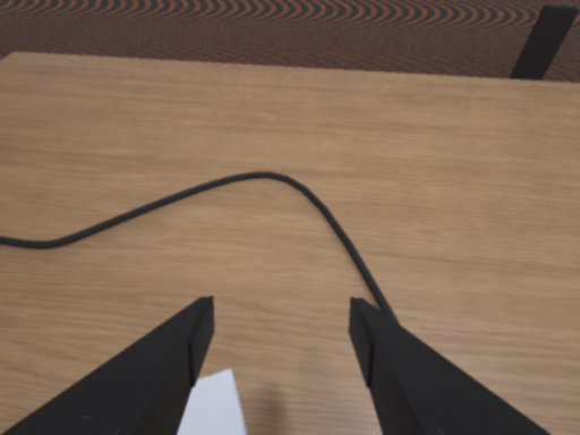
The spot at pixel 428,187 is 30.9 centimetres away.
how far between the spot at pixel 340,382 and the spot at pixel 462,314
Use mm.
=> about 93 millimetres
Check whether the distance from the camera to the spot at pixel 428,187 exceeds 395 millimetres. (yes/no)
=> no
